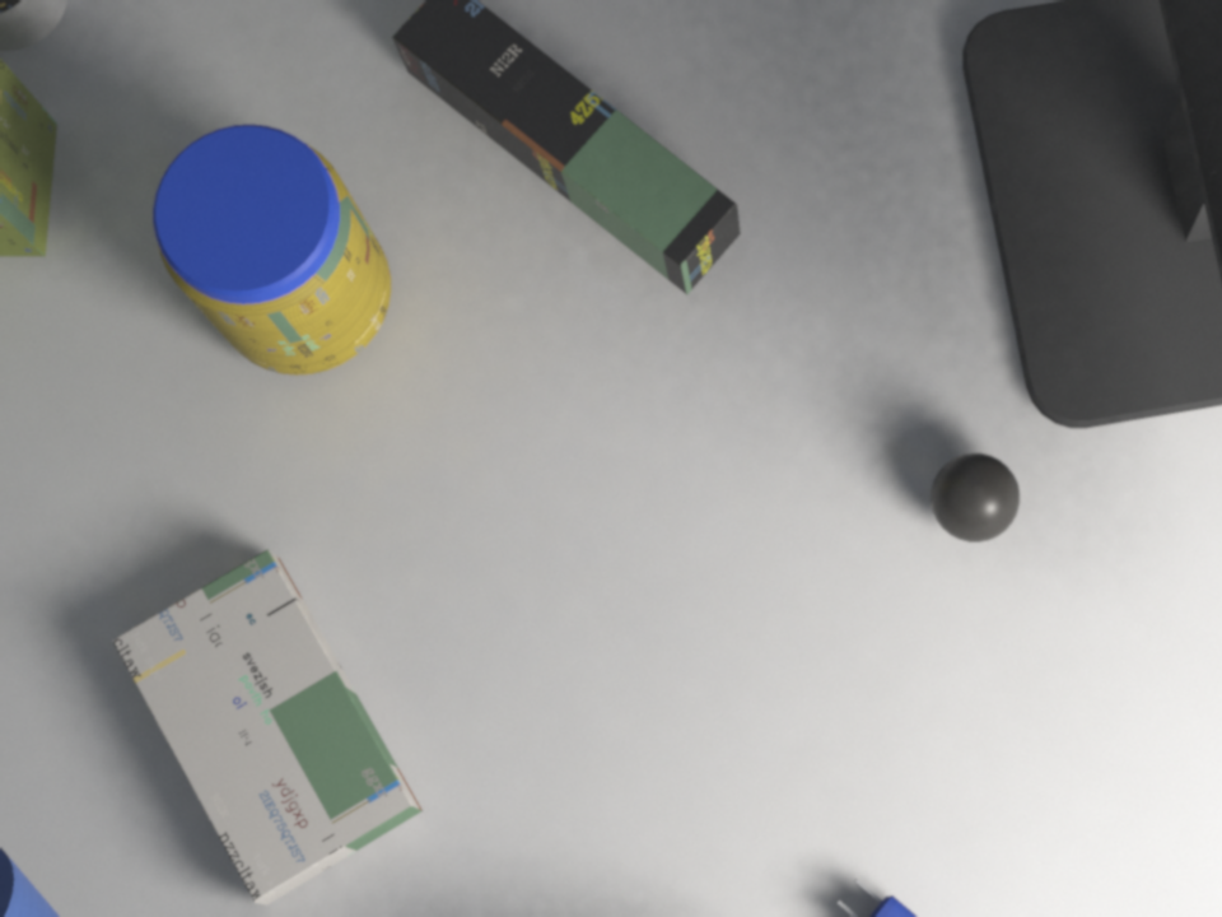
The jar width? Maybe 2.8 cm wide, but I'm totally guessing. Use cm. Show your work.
Depth ~ 102.8 cm
Opposite edges: (202, 313), (344, 185)
Apparent span = sqrt((344 - 202)**2 + (313 - 185)**2) = 191 px
Focal length ~ 2290 px
Real span = depth * apparent span / focal length = 102.8 * 191 / 2290 = 8.6 cm
